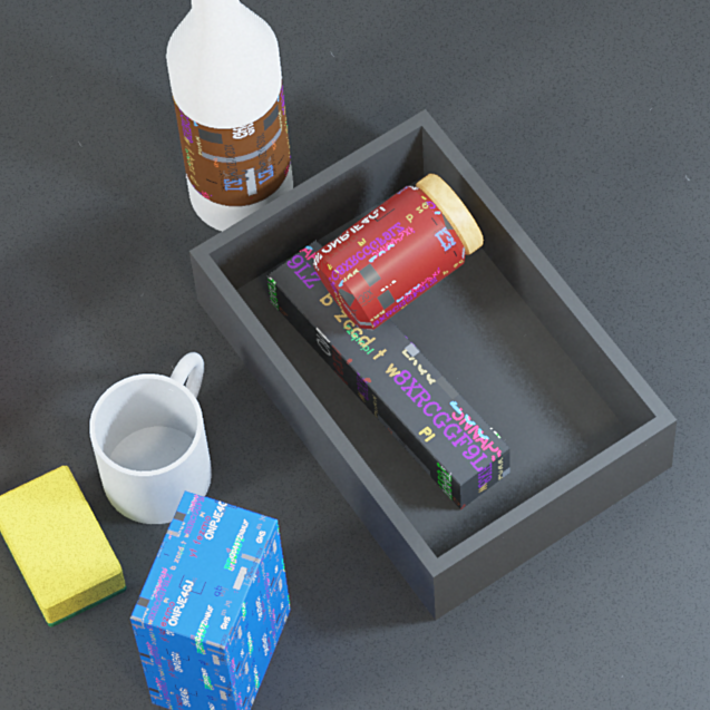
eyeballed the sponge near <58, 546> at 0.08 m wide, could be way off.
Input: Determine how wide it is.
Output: Approx. 0.06 m
